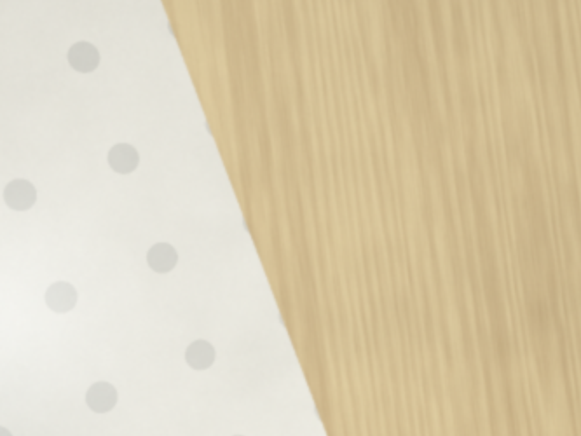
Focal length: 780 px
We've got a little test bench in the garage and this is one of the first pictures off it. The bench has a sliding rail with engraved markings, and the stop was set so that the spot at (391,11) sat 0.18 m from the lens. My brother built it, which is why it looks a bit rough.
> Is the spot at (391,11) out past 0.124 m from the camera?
Yes
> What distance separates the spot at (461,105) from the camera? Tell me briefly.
The camera depth at the spot at (461,105) is 0.184 m.
